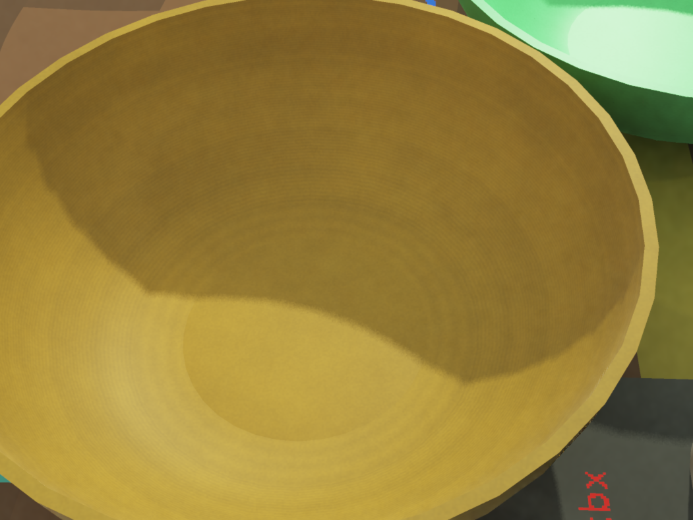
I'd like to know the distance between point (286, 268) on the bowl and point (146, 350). Roughly 4.5 centimetres.
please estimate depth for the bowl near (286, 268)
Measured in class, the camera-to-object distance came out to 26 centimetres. 26 centimetres.
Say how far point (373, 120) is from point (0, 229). Roughly 10.6 centimetres.
